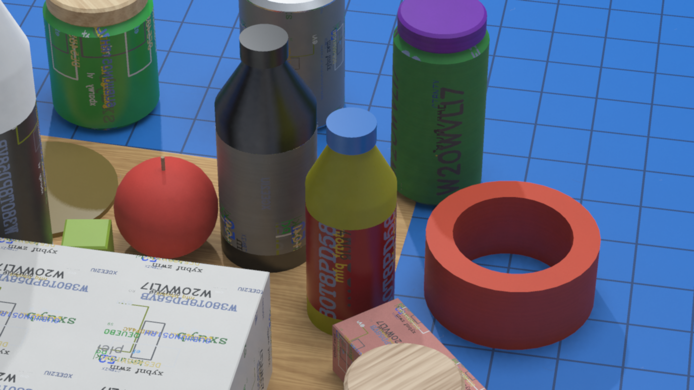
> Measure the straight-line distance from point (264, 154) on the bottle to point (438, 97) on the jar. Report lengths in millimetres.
128
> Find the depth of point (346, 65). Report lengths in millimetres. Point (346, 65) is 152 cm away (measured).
1520
